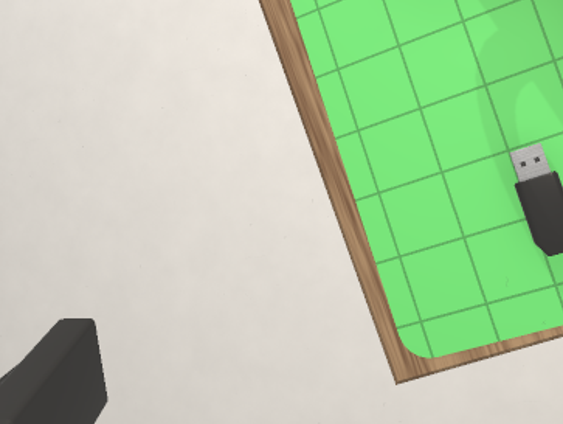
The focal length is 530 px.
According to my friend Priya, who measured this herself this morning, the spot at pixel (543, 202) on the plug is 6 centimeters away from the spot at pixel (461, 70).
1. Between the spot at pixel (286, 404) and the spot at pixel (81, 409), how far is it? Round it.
about 91 centimeters
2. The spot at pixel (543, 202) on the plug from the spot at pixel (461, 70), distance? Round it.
6 centimeters
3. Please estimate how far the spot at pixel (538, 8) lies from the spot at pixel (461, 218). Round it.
about 9 centimeters
